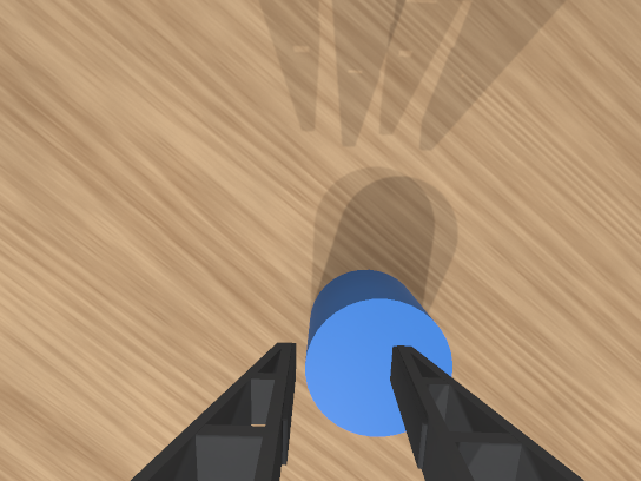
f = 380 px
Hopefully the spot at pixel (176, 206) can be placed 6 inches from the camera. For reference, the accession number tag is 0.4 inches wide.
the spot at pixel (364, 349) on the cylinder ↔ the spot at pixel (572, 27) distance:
7 inches
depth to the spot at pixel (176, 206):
8 inches
